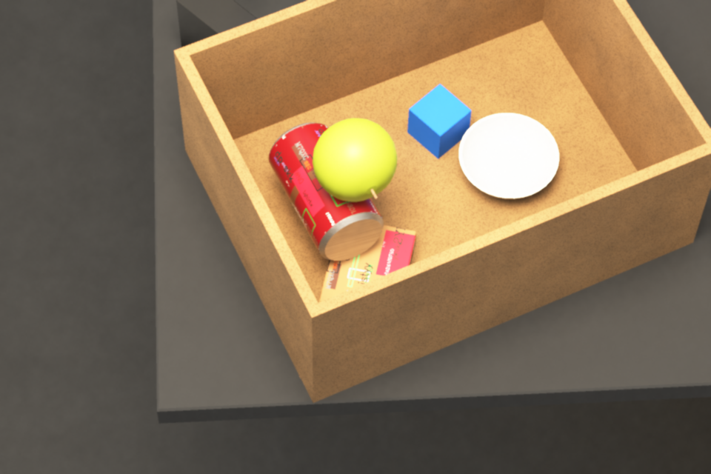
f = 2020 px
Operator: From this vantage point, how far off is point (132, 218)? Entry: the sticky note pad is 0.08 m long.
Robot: 2.87 m.
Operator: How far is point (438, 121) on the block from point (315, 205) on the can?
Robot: 0.17 m.
